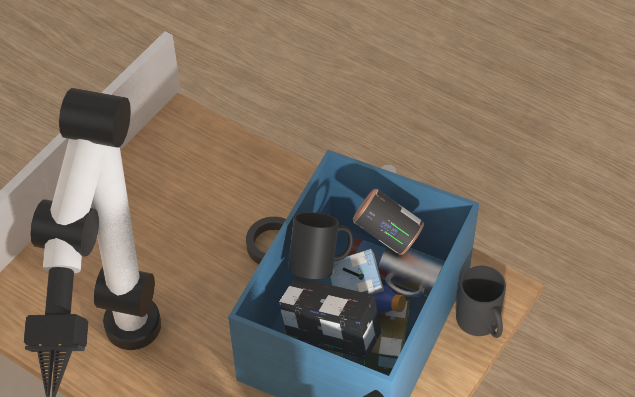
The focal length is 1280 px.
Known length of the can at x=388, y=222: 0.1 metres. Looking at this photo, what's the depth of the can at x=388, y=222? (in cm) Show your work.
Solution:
True size = 10.0 cm (given)
Endpoints: (362, 203), (414, 240)
Size in the image = √((414 − 362)² + (240 − 203)²) = 64 px
Distance from the camera = focal length × true size ÷ size in the image = 1280 × 10.0 ÷ 64 = 200.0 cm
